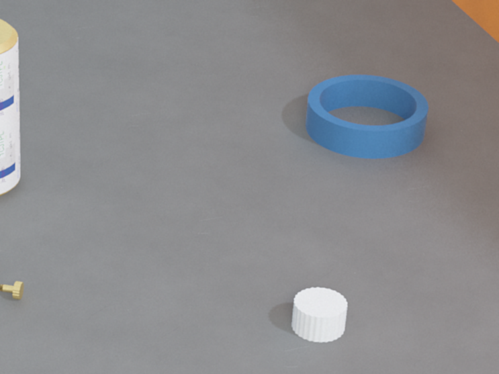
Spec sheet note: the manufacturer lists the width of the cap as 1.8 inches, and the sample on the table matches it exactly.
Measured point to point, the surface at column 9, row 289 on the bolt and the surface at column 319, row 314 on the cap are 10.9 inches apart.
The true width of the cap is 1.8 inches.
